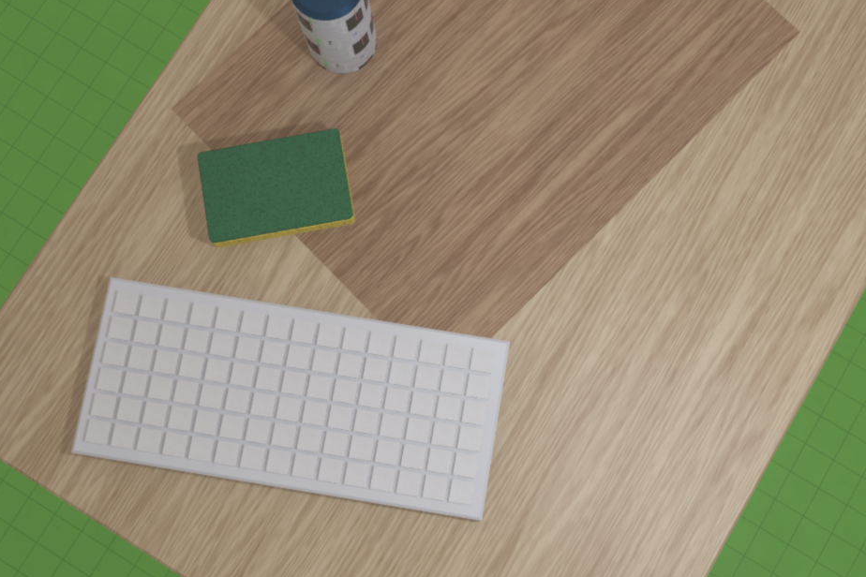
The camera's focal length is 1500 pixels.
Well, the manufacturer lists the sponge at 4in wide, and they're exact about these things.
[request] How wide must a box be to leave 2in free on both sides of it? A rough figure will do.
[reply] That comes to 8in.
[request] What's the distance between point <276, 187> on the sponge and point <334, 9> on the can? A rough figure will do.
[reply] 9in
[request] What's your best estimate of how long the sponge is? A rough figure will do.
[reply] 6in.
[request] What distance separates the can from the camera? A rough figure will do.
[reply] It's 57in away.
